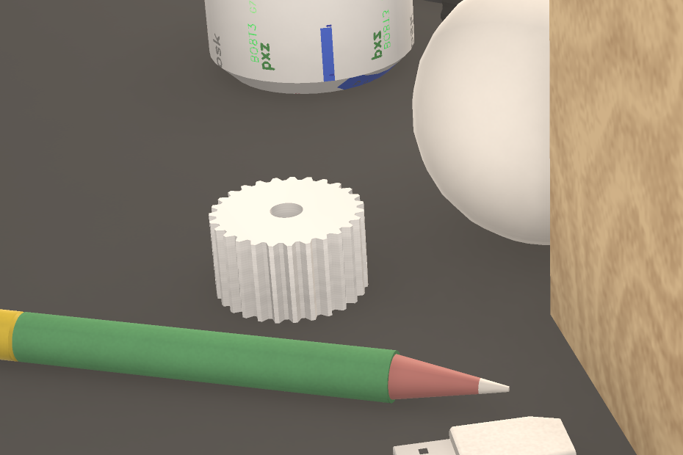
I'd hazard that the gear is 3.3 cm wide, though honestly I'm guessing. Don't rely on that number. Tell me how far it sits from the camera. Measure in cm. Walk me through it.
Real size: about 3.6 cm
Endpoints: (213, 254), (365, 245)
Size in pixels = sqrt((365 - 213)^2 + (254 - 245)^2) = 152 px
Focal length: about 1850 px
Depth = focal length * real size / size in pixels = 1850 * 3.6 / 152 = 43.8 cm
